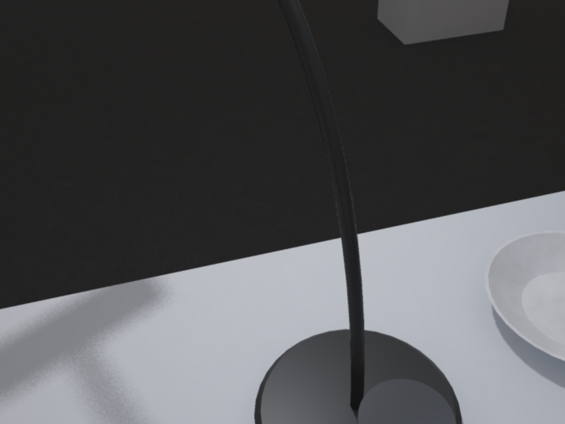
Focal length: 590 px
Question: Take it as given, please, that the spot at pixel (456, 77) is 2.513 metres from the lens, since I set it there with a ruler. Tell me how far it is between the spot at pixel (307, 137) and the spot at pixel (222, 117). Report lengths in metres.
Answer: 0.37 meters

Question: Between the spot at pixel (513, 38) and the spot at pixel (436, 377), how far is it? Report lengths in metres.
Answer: Straight line: 2.682 meters.

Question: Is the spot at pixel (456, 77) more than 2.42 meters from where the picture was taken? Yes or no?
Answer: Yes

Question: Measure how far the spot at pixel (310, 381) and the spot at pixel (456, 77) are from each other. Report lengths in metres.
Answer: It comes to 2.257 meters.

